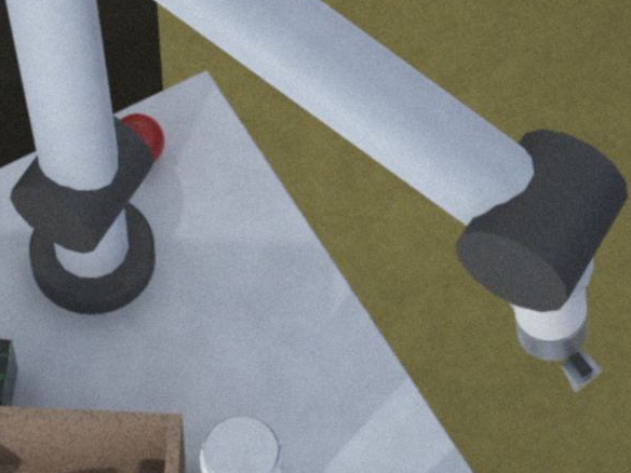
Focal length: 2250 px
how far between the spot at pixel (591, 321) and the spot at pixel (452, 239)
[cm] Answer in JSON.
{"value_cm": 25}

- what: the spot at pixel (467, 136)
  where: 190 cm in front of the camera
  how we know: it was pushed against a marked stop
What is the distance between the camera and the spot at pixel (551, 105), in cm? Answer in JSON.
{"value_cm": 381}

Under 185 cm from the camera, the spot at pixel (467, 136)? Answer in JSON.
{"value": false}

